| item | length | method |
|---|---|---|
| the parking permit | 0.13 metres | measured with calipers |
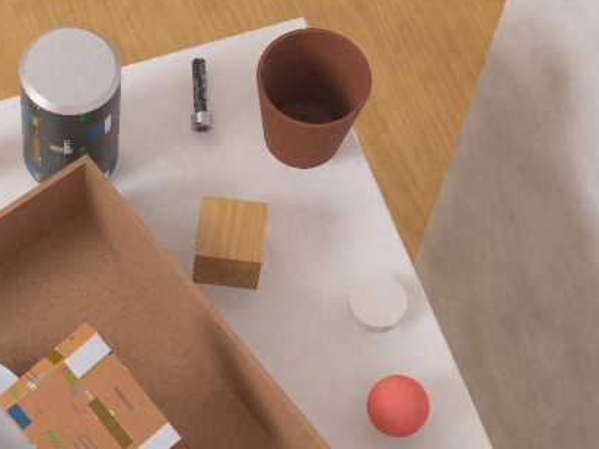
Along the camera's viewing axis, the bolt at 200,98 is 1.42 metres out.
